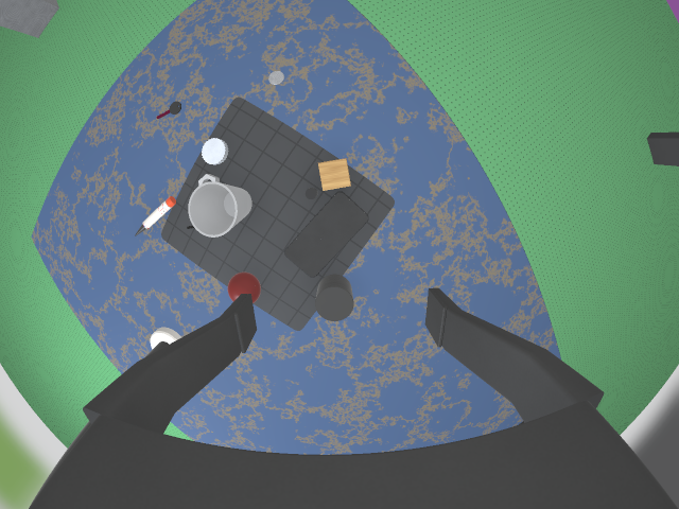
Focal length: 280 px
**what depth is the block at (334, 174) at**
39 cm or so.

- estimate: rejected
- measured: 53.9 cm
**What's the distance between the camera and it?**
53.9 cm, going by the figure you gave.

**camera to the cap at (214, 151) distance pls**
Depth: 55.8 cm.

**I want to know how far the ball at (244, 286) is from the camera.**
The depth is 58.3 cm.

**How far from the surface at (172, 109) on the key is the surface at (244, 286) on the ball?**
It comes to 47.6 cm.

